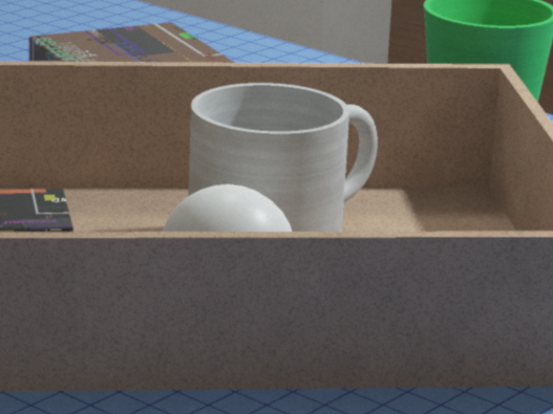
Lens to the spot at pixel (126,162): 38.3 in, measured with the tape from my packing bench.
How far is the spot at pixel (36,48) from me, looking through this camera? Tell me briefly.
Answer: That's 44.2 in.
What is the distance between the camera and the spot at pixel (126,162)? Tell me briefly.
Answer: The depth is 38.3 in.
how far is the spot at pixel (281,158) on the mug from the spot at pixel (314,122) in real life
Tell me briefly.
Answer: 2.4 in
